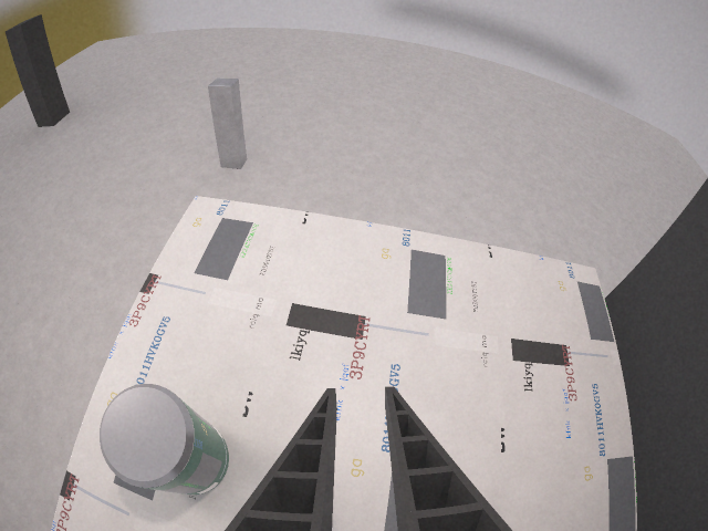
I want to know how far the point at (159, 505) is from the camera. 9.3 inches
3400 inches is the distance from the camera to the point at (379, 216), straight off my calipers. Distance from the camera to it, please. It looks closer to 65.2 inches, so I'd double-check that 3400 inches.
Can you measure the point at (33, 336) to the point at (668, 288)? 77.9 inches
